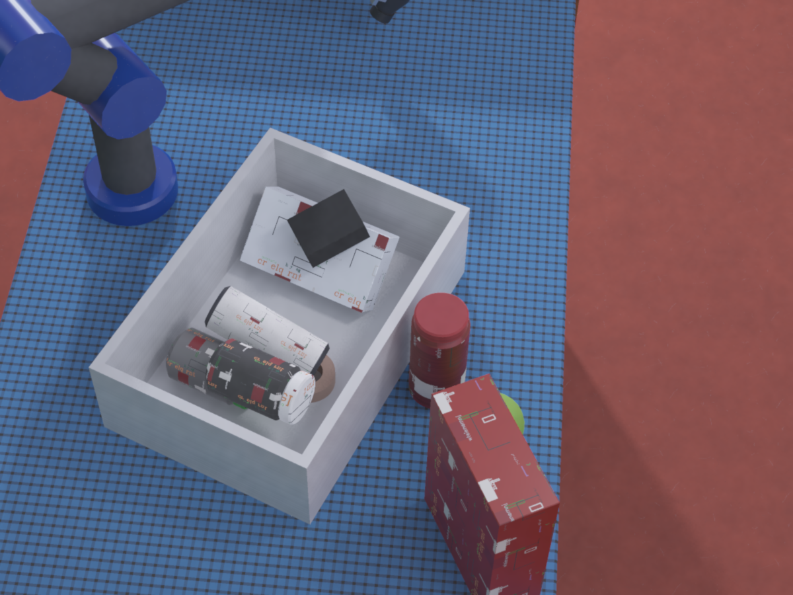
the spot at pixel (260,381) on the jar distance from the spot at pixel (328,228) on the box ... 22 centimeters
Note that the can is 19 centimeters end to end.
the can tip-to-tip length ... 19 centimeters
